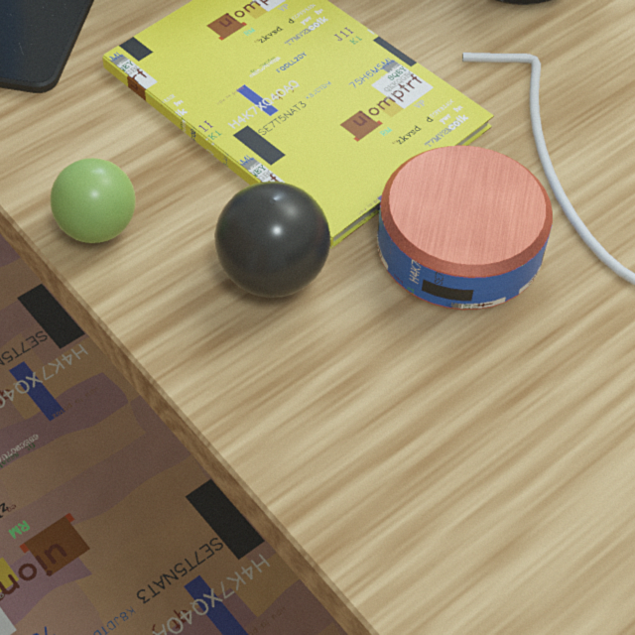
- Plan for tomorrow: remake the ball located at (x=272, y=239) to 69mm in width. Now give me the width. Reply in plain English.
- Something like 55mm.
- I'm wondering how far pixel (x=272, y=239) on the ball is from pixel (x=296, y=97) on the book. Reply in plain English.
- Approximately 141mm.
